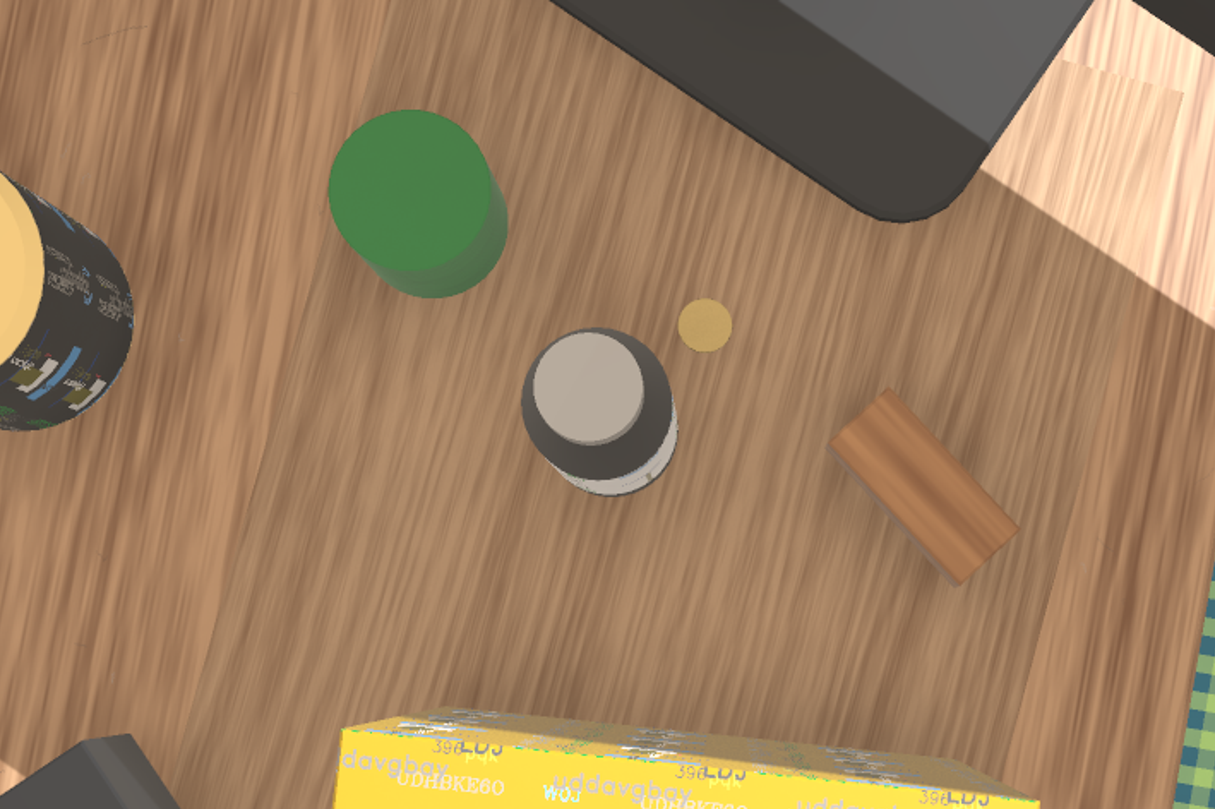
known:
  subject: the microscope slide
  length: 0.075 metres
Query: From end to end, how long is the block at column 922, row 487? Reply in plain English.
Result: The span of the block at column 922, row 487 along its longest direction is 0.062 metres.
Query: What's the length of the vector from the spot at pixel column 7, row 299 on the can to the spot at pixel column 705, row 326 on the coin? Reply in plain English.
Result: The distance from the spot at pixel column 7, row 299 on the can to the spot at pixel column 705, row 326 on the coin is 0.225 metres.
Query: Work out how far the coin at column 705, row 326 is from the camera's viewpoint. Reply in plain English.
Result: The coin at column 705, row 326 is at a depth of 0.768 metres.
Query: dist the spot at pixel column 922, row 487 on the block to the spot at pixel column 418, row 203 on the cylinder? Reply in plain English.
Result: The 3D distance between the spot at pixel column 922, row 487 on the block and the spot at pixel column 418, row 203 on the cylinder comes to 0.183 metres.
